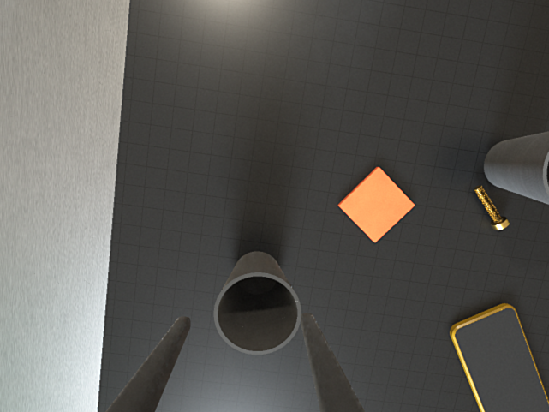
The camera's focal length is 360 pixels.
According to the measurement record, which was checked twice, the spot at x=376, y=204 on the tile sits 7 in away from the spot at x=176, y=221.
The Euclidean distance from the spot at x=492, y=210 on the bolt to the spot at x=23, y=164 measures 43 in.
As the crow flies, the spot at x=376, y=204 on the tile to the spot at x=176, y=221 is 7 in.
